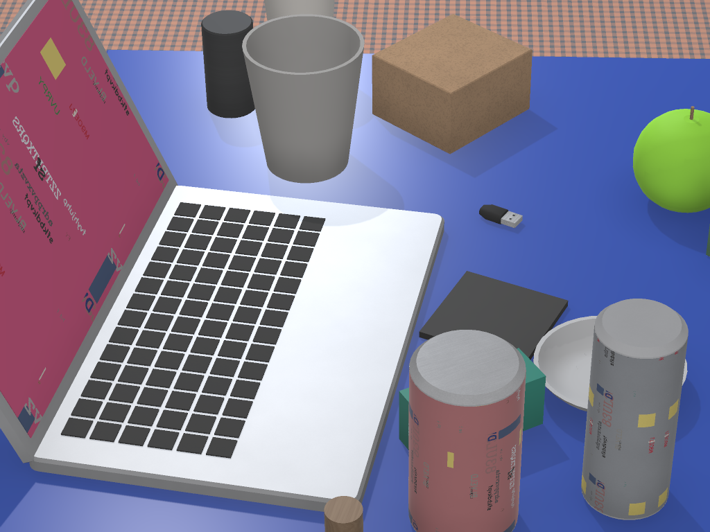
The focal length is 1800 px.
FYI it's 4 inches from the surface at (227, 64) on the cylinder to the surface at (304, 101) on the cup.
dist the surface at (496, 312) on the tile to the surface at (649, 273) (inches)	4
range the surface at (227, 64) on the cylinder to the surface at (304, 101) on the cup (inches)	4
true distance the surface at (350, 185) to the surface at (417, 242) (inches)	3
